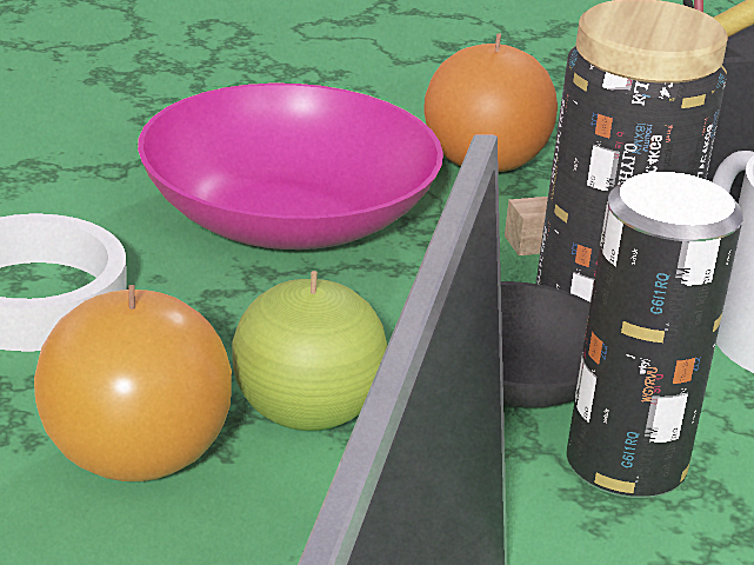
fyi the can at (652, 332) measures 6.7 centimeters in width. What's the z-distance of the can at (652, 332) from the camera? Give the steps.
True size ≈ 6.7 cm (as stated)
Edges: (587, 321), (714, 349)
Size in the image = sqrt((714 - 587)^2 + (349 - 321)^2) = 130 px
Focal length ≈ 1630 px
Depth = focal length * true size / size in the image = 1630 * 6.7 / 130 = 84.0 cm
